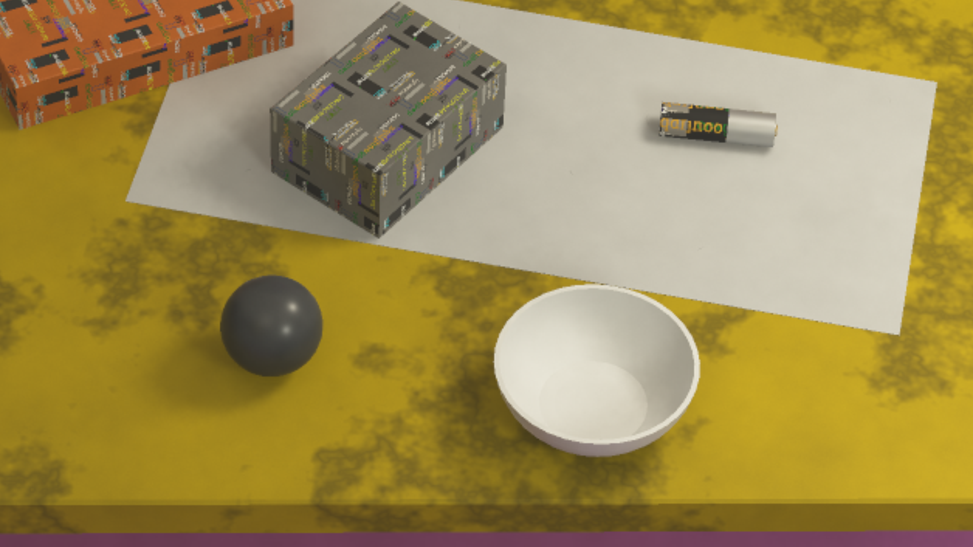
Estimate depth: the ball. 1.78 meters.
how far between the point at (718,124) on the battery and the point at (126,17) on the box 0.36 meters.
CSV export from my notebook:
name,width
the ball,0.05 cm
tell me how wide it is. I think there's been a mix-up: it looks like 0.05 meters, not 0.05 cm.
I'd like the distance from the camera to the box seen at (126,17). 1.95 meters.
